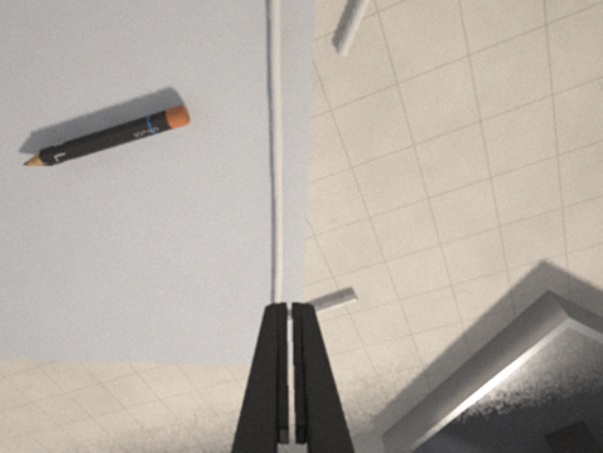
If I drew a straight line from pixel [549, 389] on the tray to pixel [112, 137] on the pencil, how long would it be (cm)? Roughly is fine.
about 31 cm
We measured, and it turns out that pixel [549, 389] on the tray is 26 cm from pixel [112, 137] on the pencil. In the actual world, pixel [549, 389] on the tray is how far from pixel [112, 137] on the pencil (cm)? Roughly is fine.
26 cm
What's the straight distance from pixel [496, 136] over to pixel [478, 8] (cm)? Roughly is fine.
about 5 cm
